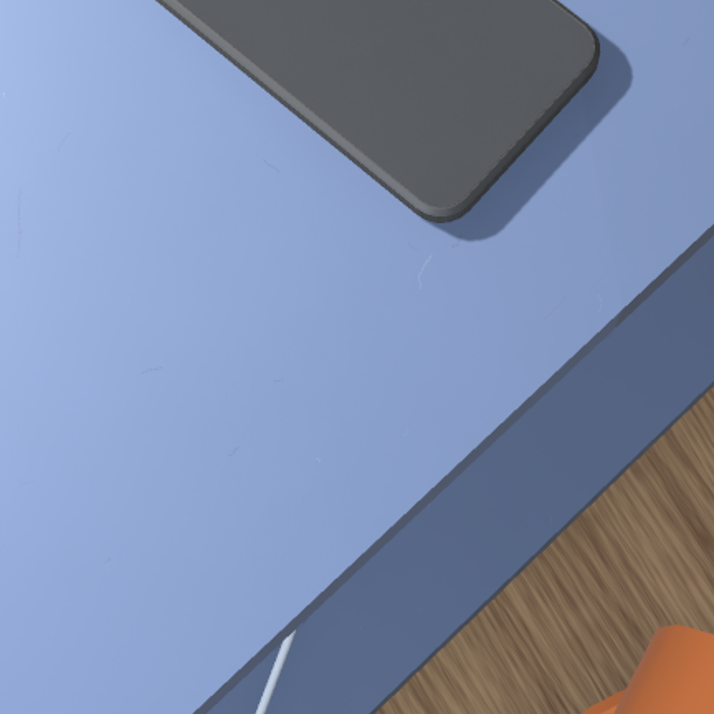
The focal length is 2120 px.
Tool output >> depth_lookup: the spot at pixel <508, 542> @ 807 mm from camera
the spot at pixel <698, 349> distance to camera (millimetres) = 824
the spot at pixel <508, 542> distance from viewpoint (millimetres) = 807
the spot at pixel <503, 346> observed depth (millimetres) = 539
